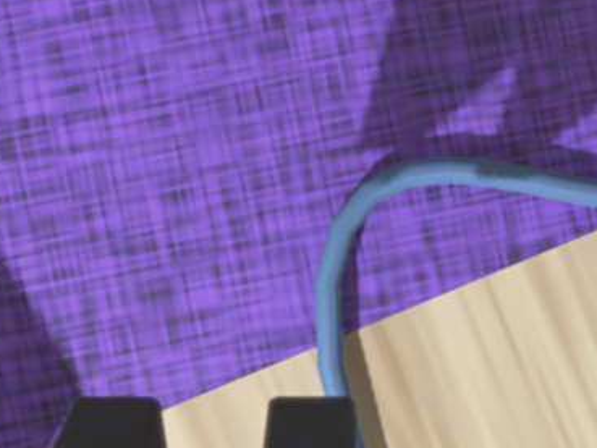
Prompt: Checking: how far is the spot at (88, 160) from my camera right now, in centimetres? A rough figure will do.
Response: About 16cm.

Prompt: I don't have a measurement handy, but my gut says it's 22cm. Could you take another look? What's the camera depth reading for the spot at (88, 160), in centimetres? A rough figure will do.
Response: About 16cm.

